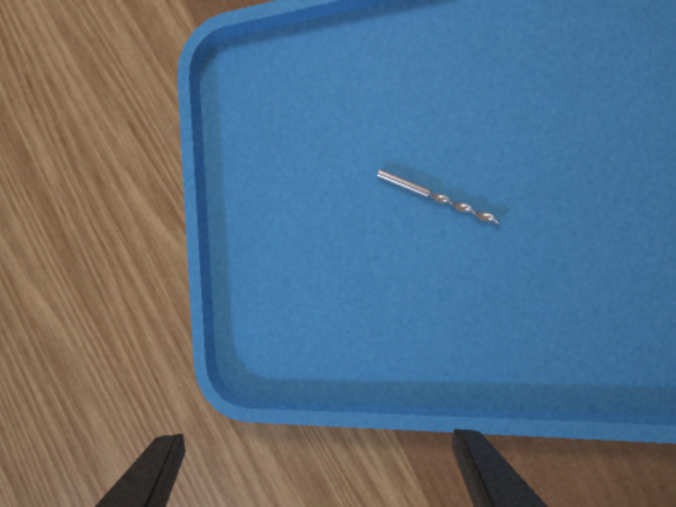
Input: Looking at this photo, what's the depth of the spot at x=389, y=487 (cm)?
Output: approx. 21.2 centimeters
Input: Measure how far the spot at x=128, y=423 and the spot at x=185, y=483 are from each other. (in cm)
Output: approx. 4.9 centimeters
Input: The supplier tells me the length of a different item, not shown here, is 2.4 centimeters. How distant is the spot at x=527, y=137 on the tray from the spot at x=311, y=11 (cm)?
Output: approx. 11.8 centimeters
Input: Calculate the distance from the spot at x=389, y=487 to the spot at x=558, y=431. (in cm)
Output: approx. 8.5 centimeters
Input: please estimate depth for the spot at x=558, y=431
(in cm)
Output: approx. 17.8 centimeters
